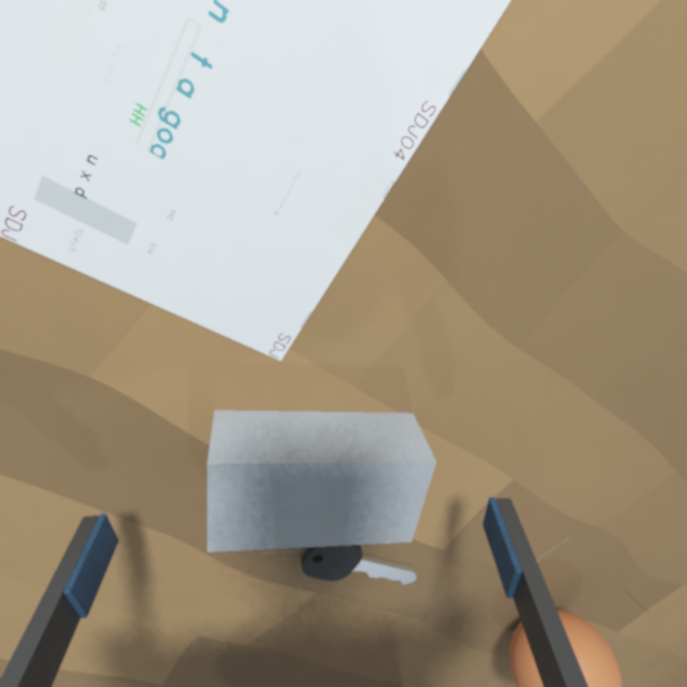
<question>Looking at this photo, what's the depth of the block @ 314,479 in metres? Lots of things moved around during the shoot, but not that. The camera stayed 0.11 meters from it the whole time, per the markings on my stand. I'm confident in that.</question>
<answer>0.11</answer>
